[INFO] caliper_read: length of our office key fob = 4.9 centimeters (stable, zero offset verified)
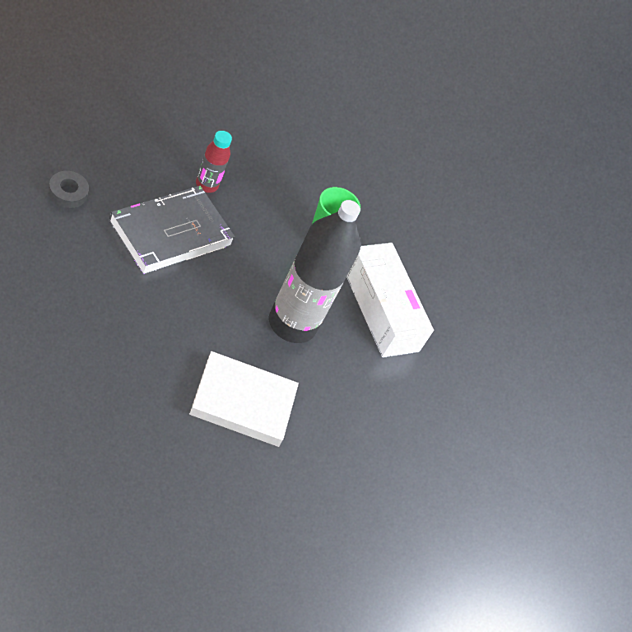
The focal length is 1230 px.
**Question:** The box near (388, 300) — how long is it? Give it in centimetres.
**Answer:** 20 centimeters

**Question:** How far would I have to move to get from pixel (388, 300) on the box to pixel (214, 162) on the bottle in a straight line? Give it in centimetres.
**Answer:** 40 centimeters

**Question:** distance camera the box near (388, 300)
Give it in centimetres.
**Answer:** 211 centimeters

